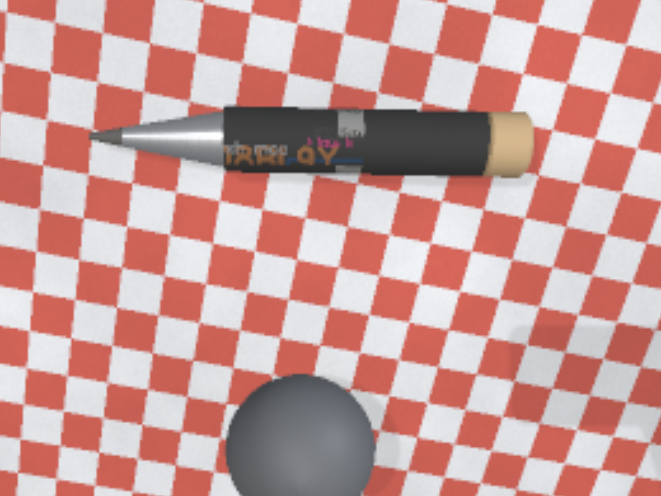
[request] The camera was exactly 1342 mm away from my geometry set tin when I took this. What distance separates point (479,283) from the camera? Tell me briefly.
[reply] Relative to the camera, point (479,283) sits at a depth of 234 mm.
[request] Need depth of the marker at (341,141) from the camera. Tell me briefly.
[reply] The distance between the lens and the marker at (341,141) is 206 mm.
